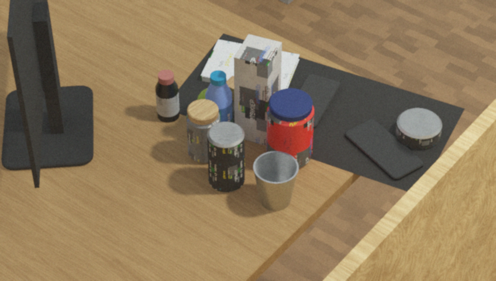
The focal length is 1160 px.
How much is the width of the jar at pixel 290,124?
0.08 m or so.
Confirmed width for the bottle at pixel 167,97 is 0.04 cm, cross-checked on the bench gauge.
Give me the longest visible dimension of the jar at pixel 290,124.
That's around 0.12 m.
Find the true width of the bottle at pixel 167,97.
I think there's been a mix-up: it looks like 0.04 m, not 0.04 cm.
